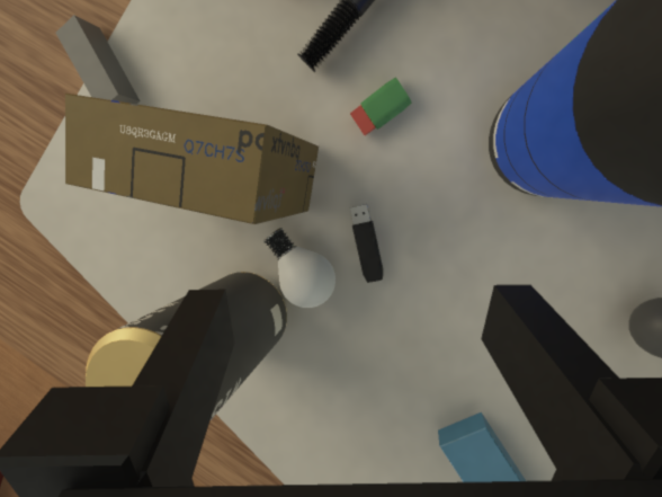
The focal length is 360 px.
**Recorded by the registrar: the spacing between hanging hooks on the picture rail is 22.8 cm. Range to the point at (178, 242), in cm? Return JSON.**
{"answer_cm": 28.7}

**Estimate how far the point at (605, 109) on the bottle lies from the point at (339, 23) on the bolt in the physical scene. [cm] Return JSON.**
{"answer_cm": 17.2}

